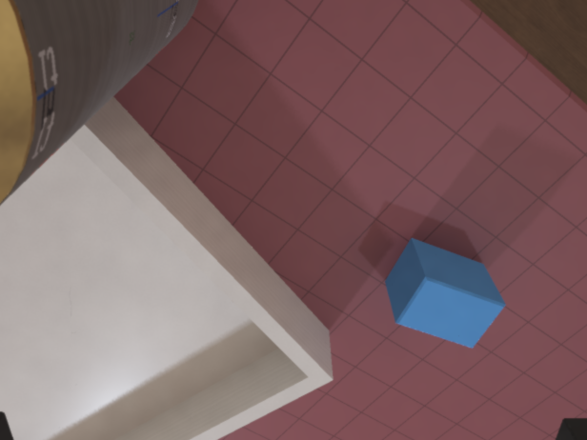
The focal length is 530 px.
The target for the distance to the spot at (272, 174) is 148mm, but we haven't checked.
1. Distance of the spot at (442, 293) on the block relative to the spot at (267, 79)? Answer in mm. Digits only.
102
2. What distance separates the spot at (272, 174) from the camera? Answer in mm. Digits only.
207
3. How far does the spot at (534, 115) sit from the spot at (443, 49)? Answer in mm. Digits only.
44
